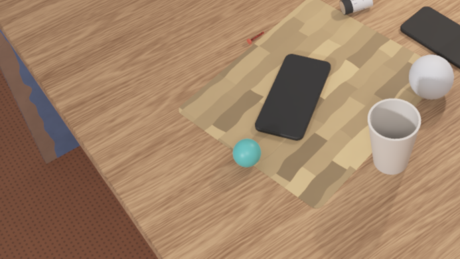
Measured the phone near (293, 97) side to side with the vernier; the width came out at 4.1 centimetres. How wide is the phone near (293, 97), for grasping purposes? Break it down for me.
Real span ≈ 4.1 cm (from the question)
So the width is 4.1 cm.
